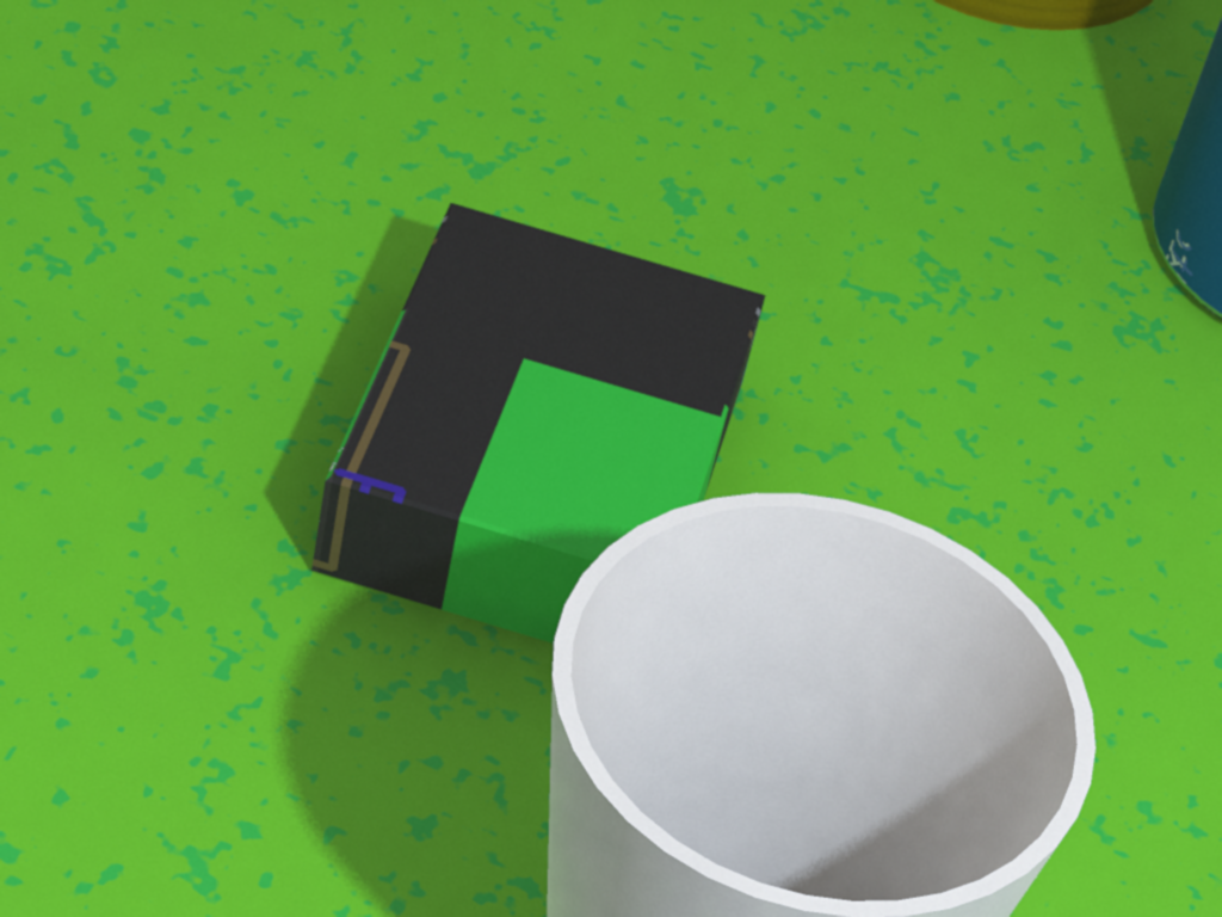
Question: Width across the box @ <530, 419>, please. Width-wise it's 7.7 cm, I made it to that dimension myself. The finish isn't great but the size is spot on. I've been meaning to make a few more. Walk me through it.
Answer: Actual size = 7.7 cm (your figure)
So the width is 7.7 cm.
